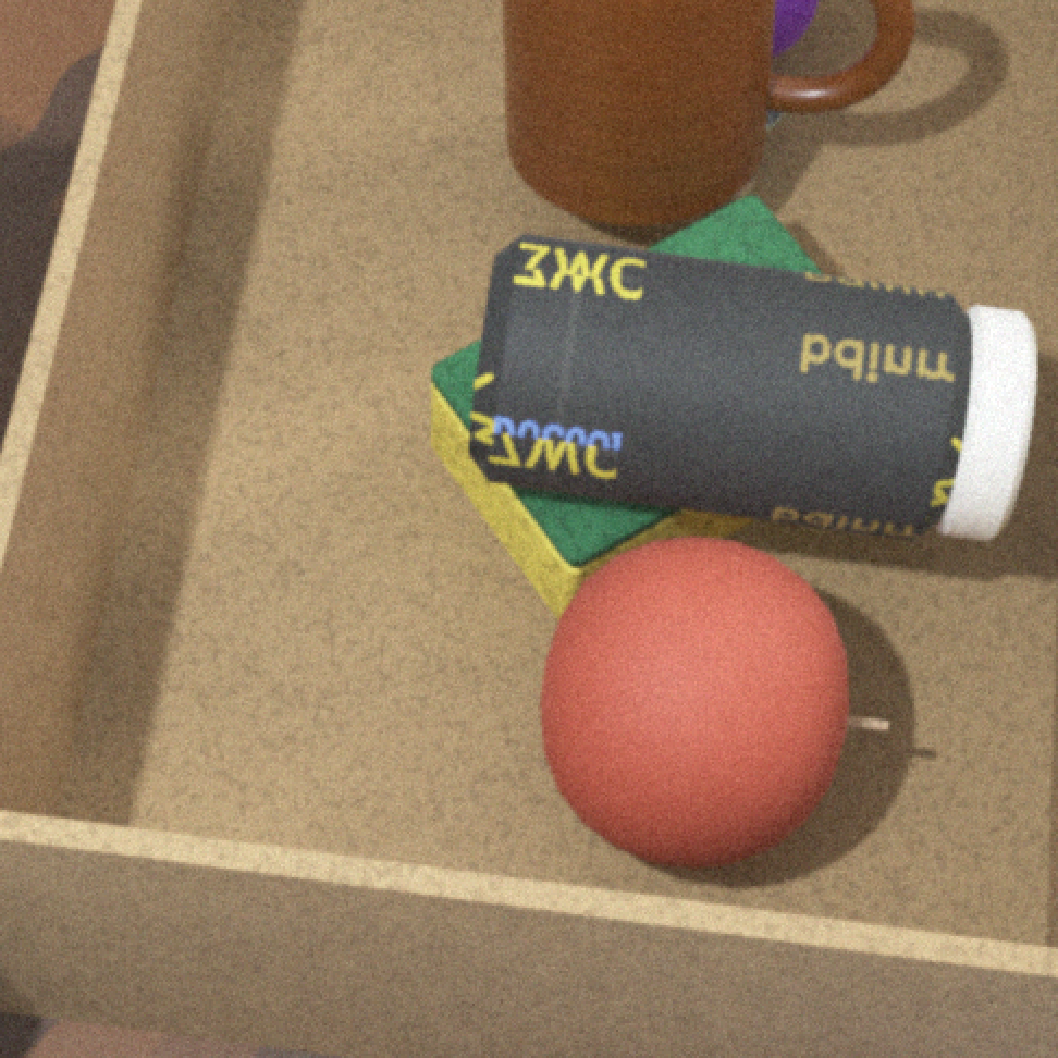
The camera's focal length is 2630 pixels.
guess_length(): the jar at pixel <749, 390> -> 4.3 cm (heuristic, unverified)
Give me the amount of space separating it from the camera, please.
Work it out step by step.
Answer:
True size ≈ 13.0 cm
Edge pixels: (478, 354), (1028, 429)
Size in the image = √((1028 - 478)² + (429 - 354)²) = 555 px
Distance from the camera = focal length · true size / size in the image = 2630 · 13.0 / 555 = 61.6 cm
